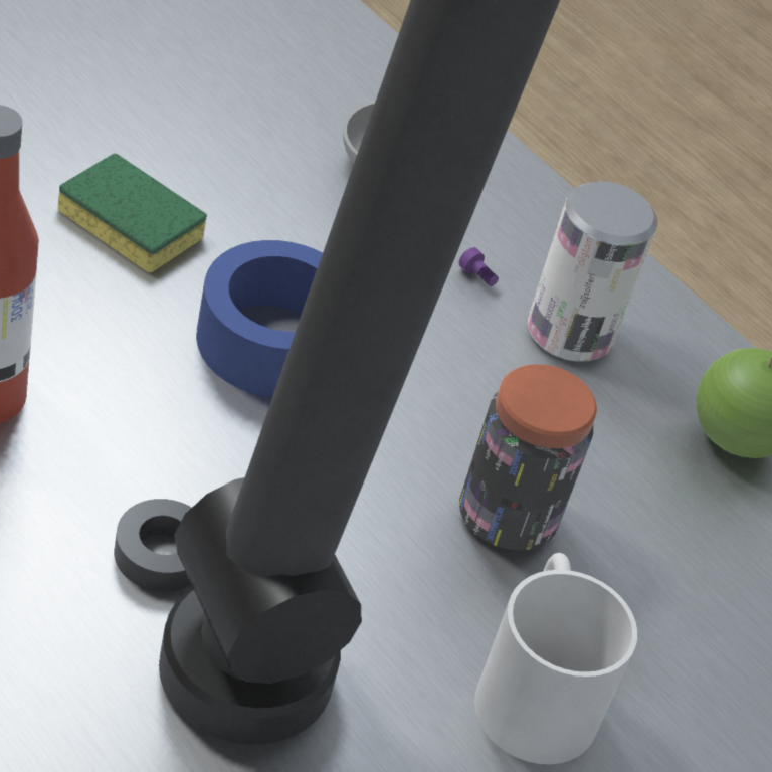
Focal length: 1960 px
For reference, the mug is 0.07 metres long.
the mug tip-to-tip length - 0.07 metres
